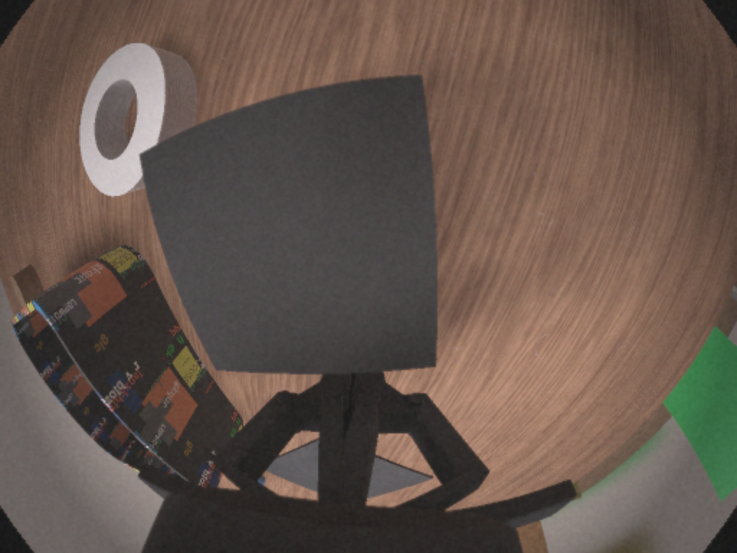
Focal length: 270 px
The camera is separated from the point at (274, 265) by 43 millimetres.
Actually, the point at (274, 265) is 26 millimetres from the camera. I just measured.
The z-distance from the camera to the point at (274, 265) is 26 millimetres.
